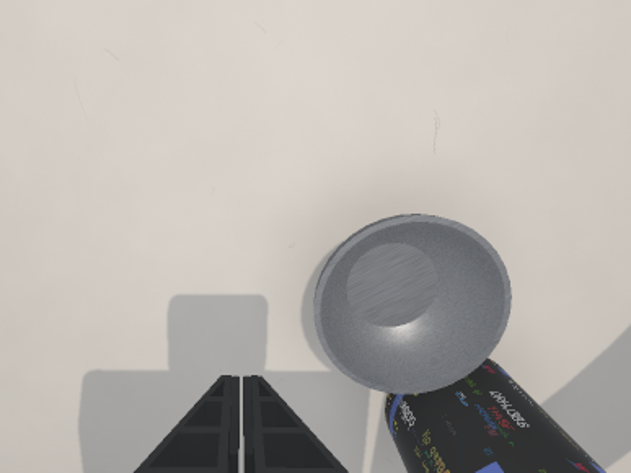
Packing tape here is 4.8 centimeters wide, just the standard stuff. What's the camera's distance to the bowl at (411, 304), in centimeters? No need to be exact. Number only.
25
